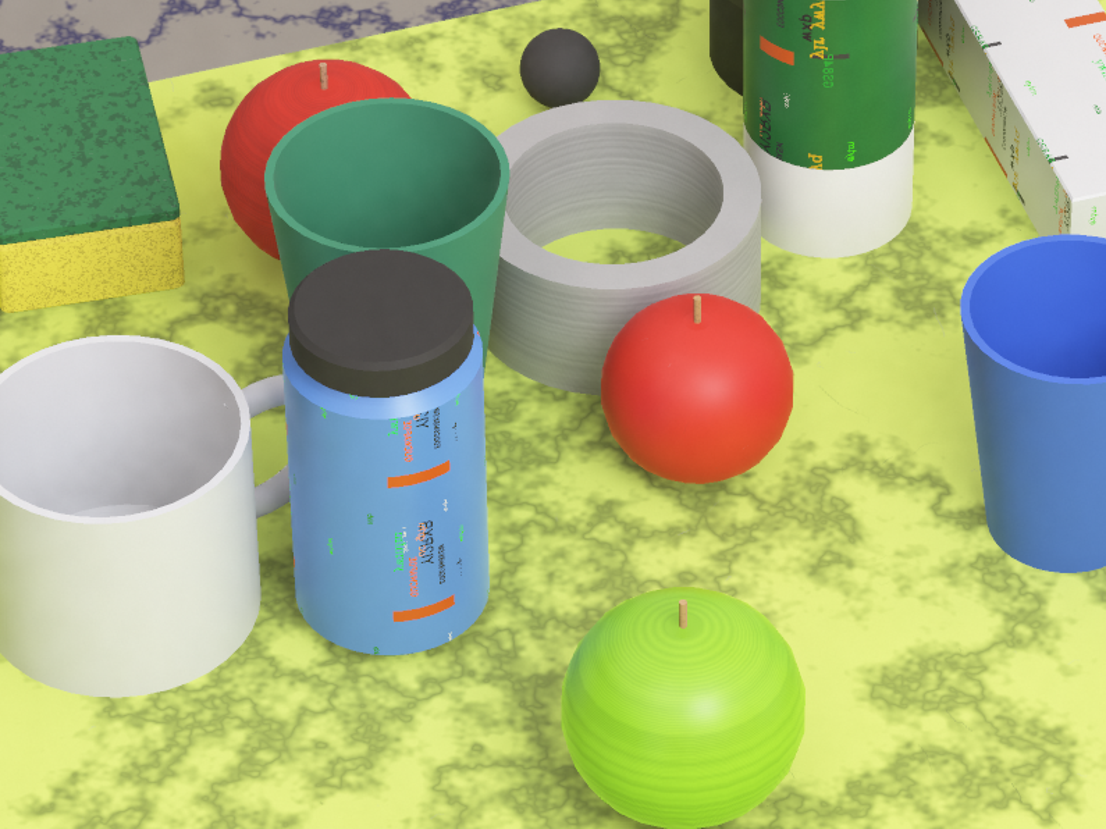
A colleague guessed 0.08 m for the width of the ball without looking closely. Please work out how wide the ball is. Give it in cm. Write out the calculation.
Depth: about 226.5 cm
Endpoints: (521, 68), (598, 68)
Apparent size = 598 - 521 = 77 px
Focal length: about 6320 px
Actual size = depth * apparent size / focal length = 226.5 * 77 / 6320 = 2.8 cm
